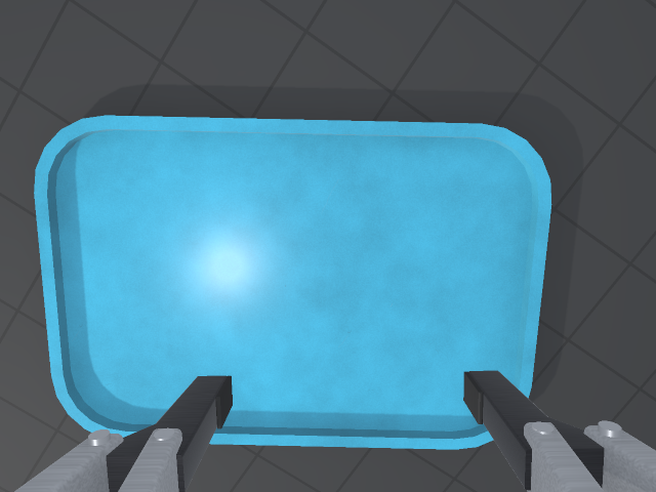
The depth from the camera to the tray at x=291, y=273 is 0.262 metres.
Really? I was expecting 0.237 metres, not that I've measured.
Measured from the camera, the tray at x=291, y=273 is 0.262 metres away.
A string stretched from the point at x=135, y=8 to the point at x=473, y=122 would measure 0.192 metres.
